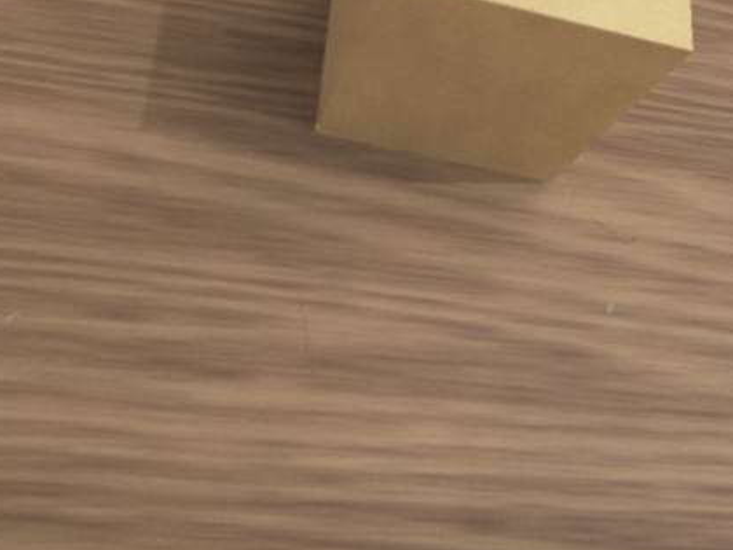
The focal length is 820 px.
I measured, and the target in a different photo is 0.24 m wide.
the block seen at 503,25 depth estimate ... 0.125 m.
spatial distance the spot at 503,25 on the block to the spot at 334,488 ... 0.076 m.
